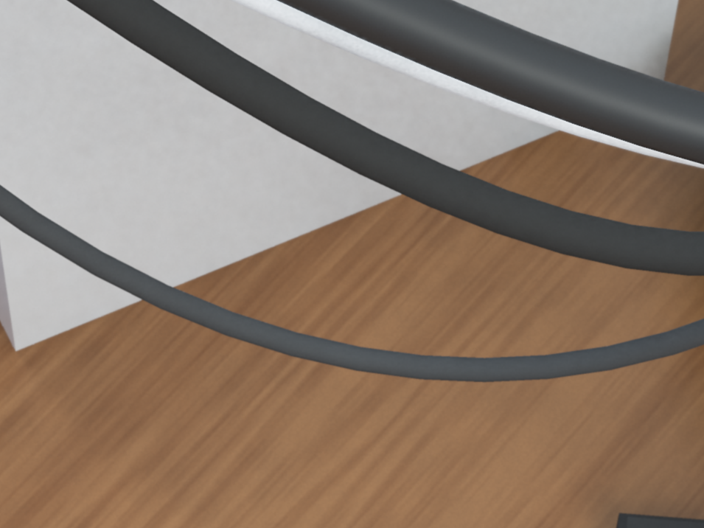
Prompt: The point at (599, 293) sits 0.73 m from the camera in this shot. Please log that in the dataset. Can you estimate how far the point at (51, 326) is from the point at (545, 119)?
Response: The vector from the point at (545, 119) to the point at (51, 326) has a length of 0.243 m.

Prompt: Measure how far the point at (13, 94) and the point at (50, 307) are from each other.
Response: Straight-line distance, the point at (13, 94) to the point at (50, 307): 0.087 m.

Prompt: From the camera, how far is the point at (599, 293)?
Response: Measured from the camera, the point at (599, 293) is 0.73 m away.

